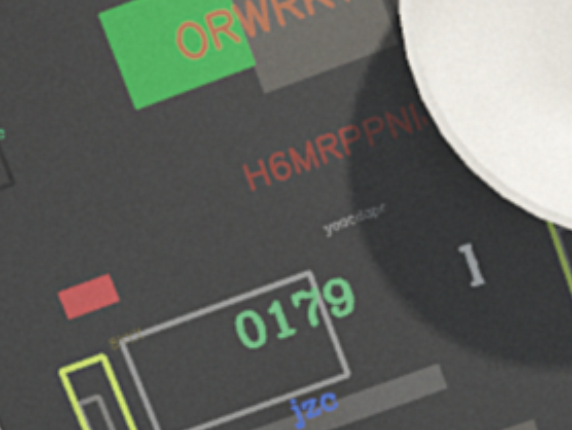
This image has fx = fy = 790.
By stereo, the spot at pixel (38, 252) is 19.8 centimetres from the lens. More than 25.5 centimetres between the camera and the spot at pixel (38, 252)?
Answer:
no
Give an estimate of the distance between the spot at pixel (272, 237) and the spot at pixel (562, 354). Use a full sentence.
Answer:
A string stretched from the spot at pixel (272, 237) to the spot at pixel (562, 354) would measure 7.6 centimetres.
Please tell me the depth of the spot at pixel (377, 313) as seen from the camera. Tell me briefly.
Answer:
The depth of the spot at pixel (377, 313) is 18.9 centimetres.
